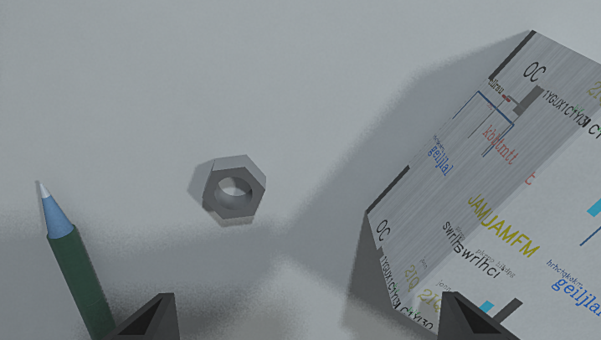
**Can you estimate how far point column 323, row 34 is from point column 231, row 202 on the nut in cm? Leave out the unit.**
6

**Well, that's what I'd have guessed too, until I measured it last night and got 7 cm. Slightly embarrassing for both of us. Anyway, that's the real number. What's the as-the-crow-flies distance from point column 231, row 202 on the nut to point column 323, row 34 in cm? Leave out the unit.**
7

